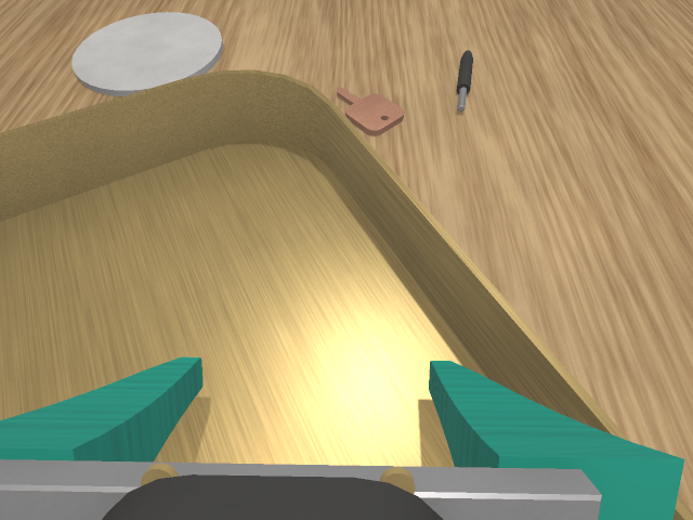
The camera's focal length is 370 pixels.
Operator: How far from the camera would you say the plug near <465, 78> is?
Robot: 0.215 meters
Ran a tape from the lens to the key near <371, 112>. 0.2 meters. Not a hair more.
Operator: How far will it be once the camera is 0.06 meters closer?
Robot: 0.14 meters
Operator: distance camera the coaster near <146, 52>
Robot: 0.233 meters
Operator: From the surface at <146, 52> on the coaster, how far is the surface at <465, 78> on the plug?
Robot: 0.194 meters
